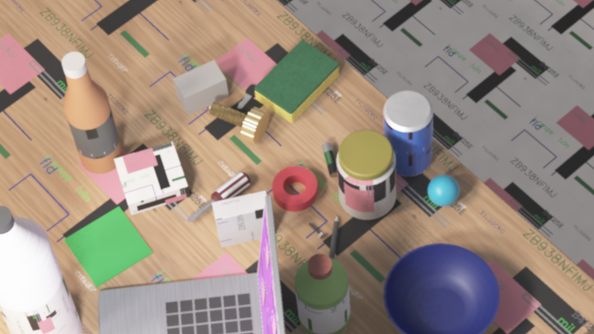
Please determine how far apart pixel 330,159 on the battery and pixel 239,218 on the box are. Approx. 0.18 meters.
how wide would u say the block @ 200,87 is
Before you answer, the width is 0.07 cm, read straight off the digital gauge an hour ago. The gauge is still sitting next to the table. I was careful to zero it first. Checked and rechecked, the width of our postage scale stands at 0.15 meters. 0.07 cm can't be right. It looks like about 0.07 meters.
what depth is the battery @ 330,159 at Approx. 2.24 meters.
